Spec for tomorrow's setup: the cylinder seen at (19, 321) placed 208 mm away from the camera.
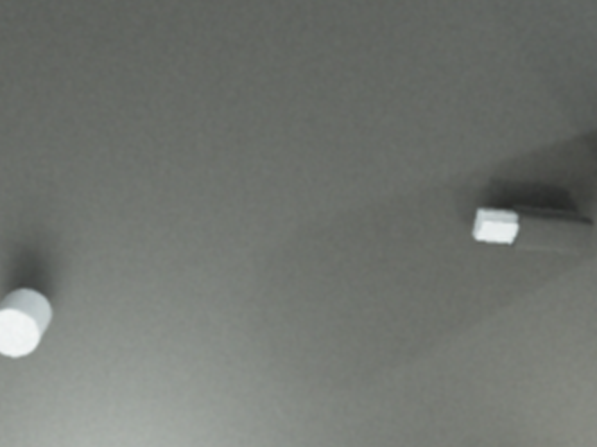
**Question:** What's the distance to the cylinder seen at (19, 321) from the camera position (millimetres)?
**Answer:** 291 mm

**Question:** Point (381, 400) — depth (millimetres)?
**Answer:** 340 mm

